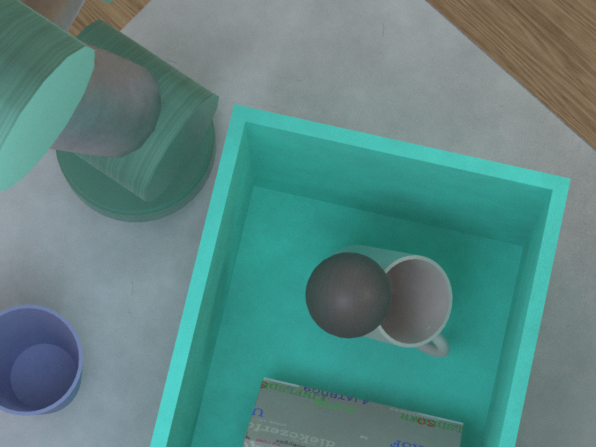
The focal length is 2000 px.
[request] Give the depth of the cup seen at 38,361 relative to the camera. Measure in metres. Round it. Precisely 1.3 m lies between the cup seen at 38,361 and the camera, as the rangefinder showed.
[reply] 1.3
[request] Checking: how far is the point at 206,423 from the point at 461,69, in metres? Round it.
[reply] 0.3
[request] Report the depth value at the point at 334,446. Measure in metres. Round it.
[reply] 1.2
